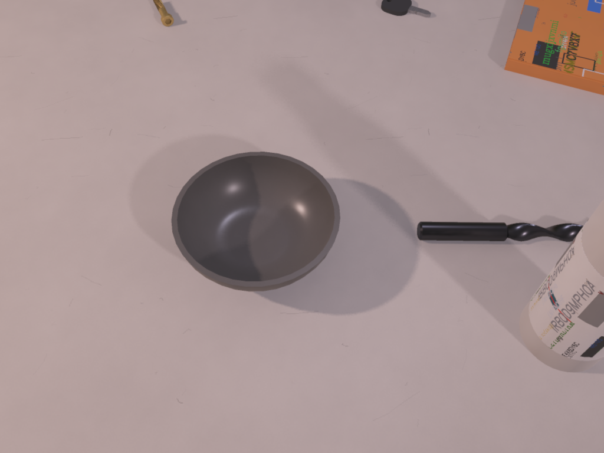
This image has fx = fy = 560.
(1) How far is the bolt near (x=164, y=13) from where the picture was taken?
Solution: 17.3 inches.
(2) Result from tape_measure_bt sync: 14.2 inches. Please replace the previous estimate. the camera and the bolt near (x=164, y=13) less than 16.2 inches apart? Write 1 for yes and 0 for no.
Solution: 1
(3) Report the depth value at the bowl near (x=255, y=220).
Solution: 10.6 inches.
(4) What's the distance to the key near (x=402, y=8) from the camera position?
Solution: 14.7 inches.
